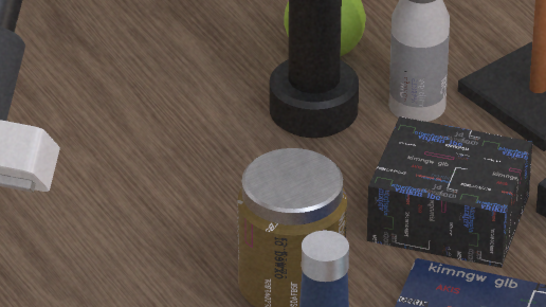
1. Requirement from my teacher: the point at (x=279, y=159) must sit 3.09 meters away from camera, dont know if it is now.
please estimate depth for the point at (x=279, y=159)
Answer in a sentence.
Seen from the camera, the point at (x=279, y=159) lies at a depth of 2.31 meters.
